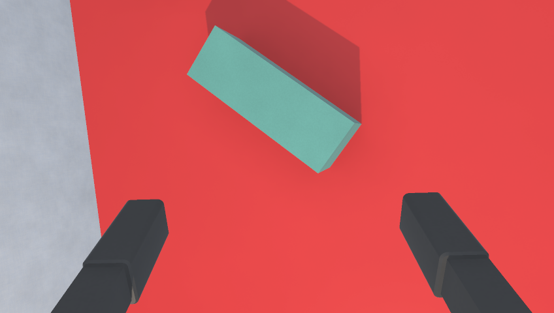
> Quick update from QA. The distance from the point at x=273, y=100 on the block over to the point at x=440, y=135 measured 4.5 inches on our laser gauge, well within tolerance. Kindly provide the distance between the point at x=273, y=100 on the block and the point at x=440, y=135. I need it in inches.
4.5 inches
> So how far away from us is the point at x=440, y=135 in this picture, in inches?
10.1 inches
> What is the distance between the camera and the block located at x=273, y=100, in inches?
9.8 inches
